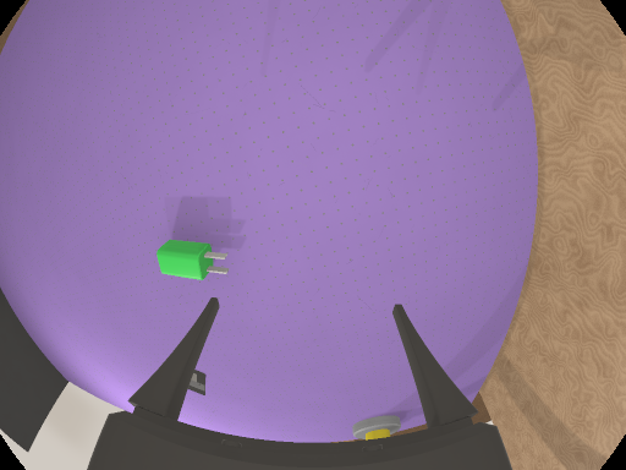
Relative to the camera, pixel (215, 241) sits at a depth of 170 mm.
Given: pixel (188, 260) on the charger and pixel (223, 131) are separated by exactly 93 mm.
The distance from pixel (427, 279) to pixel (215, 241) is 178 mm.
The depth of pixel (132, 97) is 121 mm.
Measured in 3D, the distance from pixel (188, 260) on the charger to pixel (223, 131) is 93 mm.
